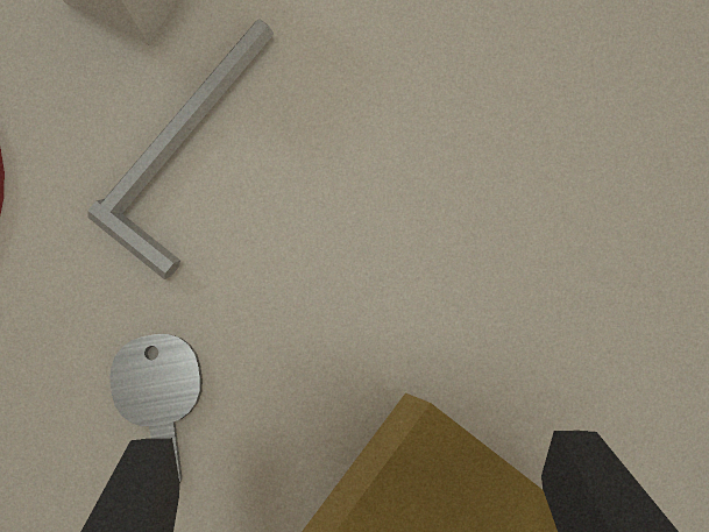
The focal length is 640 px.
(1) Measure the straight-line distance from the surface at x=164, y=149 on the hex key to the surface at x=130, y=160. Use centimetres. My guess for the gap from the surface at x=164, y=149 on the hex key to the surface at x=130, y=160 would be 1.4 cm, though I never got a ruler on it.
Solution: 1.3
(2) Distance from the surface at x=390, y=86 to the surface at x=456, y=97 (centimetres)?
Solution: 2
